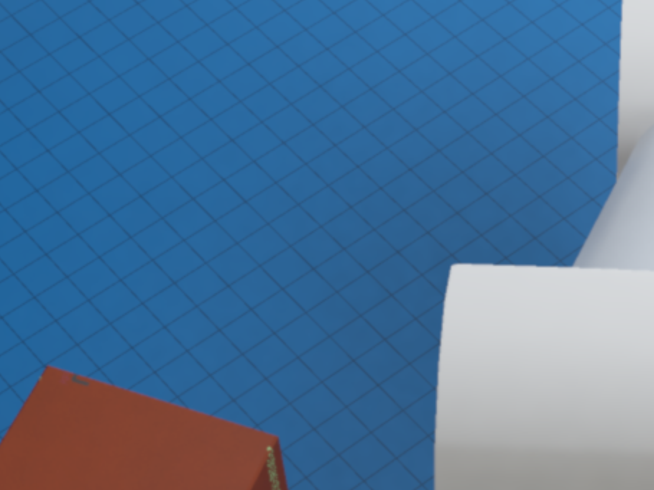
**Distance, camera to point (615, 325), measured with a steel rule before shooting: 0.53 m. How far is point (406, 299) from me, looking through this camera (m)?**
0.898

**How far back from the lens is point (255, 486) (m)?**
0.626

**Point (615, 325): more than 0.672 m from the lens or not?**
no

